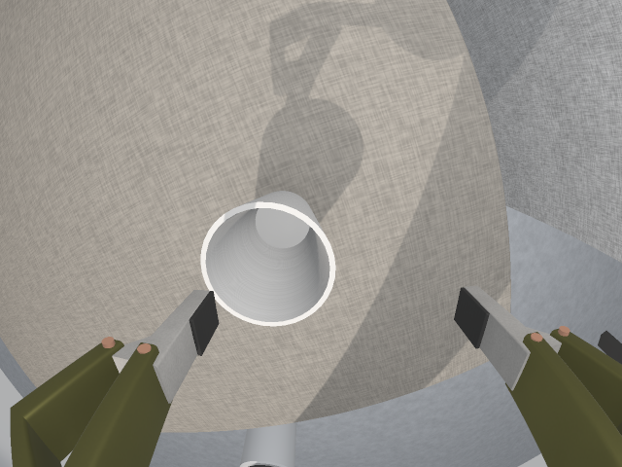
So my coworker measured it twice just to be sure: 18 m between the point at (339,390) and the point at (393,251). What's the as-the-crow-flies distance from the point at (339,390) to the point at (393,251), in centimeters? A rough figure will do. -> Roughly 18 centimetres. The 18 m figure must have the wrong number or unit.
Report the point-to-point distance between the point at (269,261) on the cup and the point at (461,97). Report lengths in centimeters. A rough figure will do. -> Approx. 21 centimetres
